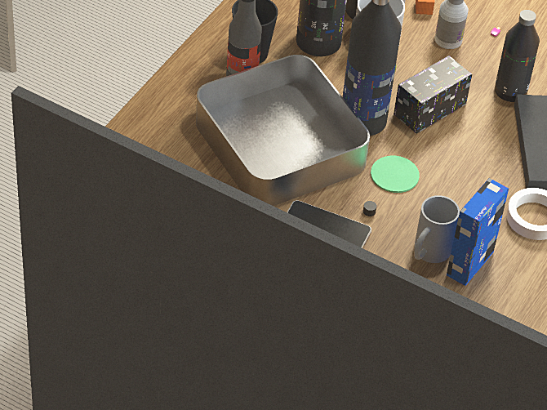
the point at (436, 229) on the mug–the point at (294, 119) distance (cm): 41
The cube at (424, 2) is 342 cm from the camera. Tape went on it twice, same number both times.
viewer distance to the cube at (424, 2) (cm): 342
